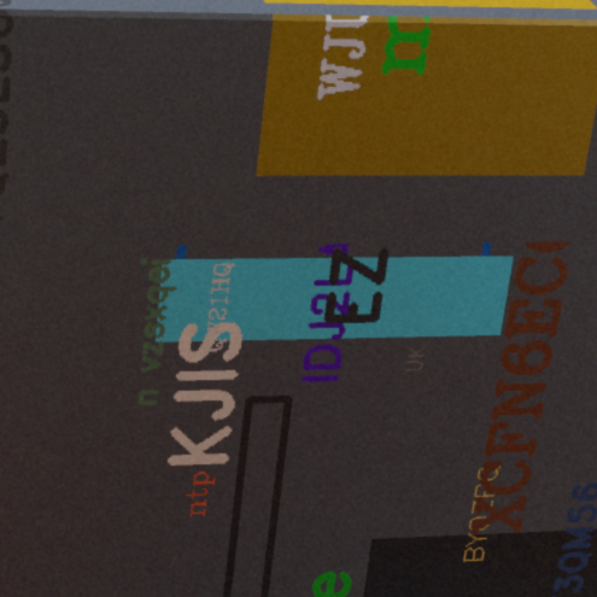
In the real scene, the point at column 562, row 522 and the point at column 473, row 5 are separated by 10 cm, point to point.
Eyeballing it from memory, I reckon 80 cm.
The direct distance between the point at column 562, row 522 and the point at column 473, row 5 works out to 10 cm.
